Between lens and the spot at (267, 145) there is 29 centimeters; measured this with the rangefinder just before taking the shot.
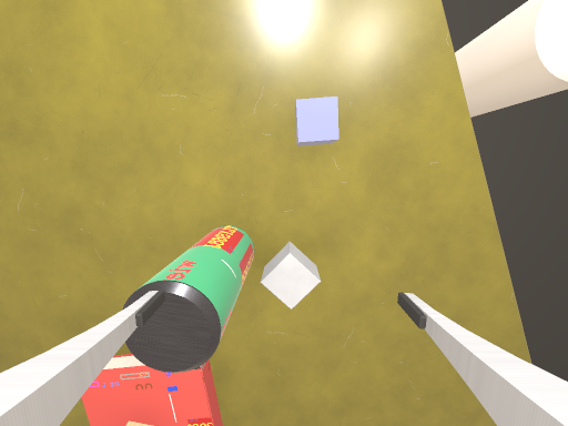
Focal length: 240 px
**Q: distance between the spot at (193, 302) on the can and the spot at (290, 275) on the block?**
Straight line: 13.5 centimeters.

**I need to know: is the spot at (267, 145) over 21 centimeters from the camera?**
Yes

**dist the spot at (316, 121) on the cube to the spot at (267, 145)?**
7 centimeters

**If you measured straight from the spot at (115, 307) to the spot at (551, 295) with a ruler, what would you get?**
172.6 centimeters

